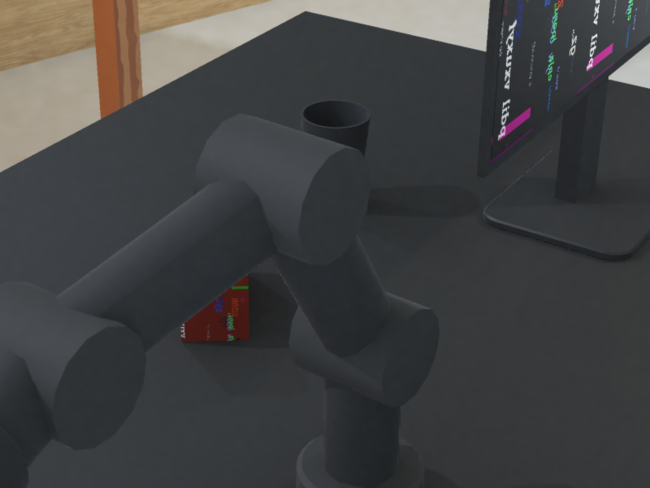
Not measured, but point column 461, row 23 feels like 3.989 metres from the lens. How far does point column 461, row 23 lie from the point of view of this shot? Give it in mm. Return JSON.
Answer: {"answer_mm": 4497}
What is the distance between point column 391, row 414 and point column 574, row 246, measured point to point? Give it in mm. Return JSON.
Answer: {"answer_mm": 474}
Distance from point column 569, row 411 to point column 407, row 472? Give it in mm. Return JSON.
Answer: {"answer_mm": 200}
